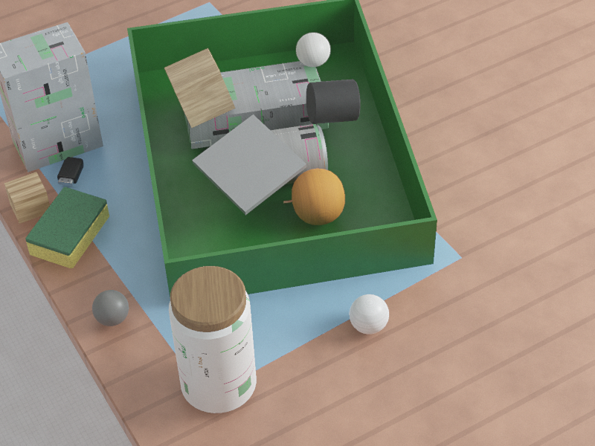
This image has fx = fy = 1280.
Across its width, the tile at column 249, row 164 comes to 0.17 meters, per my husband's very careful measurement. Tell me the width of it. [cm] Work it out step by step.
Real span = 17.0 cm (from the question)
No estimate is needed, so the answer is 17.0 cm.
